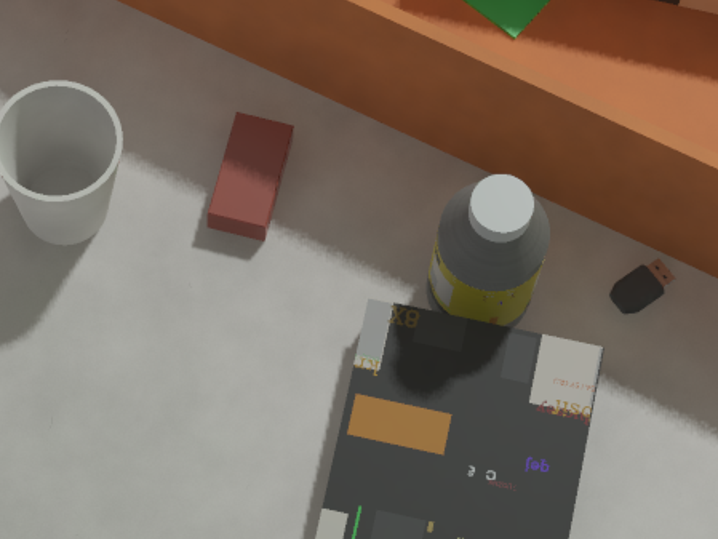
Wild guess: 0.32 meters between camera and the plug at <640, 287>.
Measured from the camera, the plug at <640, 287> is 1.38 meters away.
